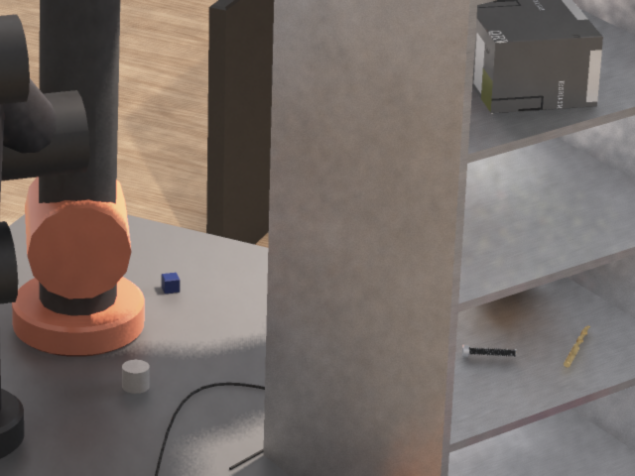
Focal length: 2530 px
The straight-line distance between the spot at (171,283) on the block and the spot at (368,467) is 0.5 metres.
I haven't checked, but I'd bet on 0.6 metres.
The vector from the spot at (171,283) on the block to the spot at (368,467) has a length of 0.5 metres.
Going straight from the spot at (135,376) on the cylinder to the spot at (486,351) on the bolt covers 0.4 metres.
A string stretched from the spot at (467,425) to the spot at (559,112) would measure 0.3 metres.
